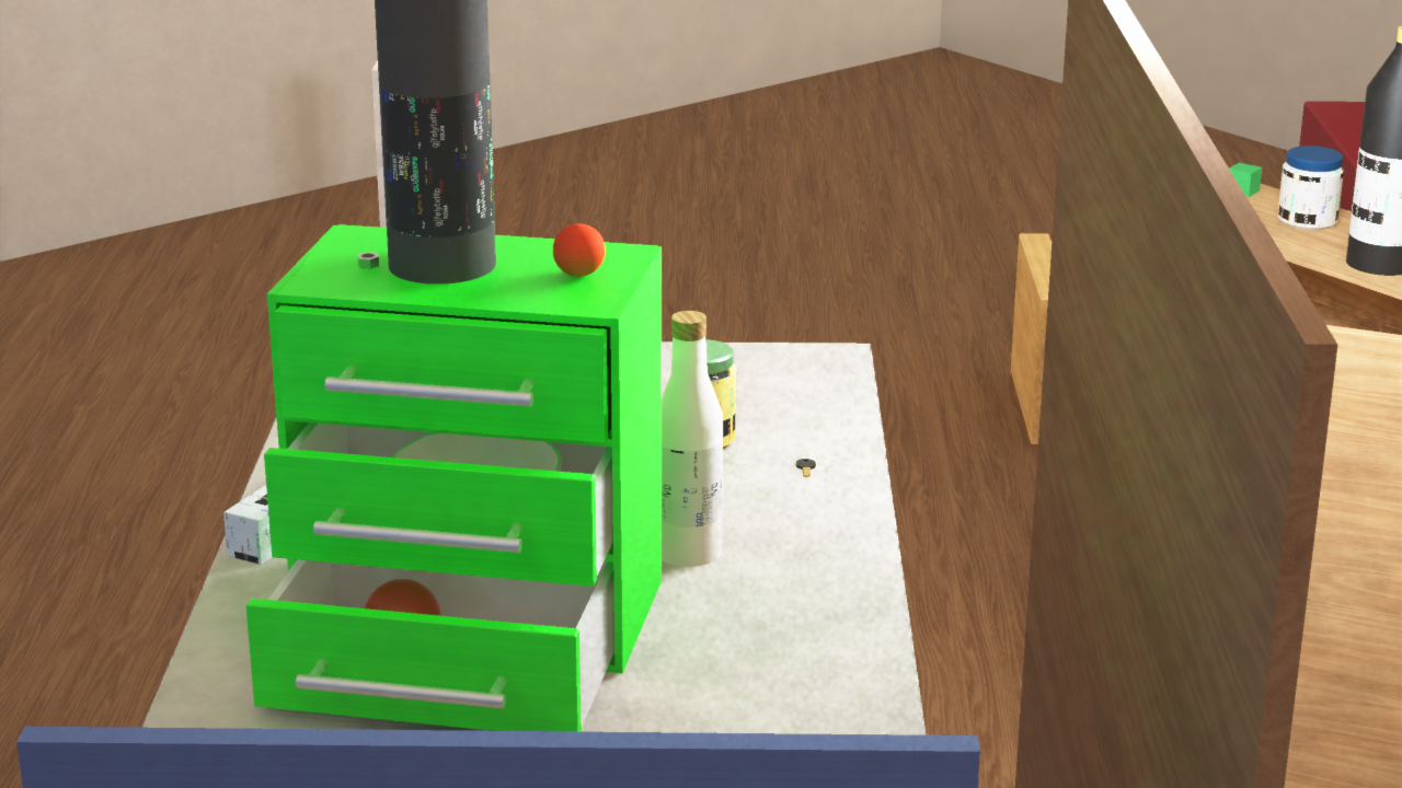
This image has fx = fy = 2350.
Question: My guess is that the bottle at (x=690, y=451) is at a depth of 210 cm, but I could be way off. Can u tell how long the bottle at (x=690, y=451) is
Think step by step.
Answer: Distance from the camera ~ 208.5 cm
Endpoints: (692, 311), (692, 566)
Span in pixels = 566 - 311 = 255 px
Physical span = distance from the camera * span in pixels / focal length = 208.5 * 255 / 2350 = 22.6 cm
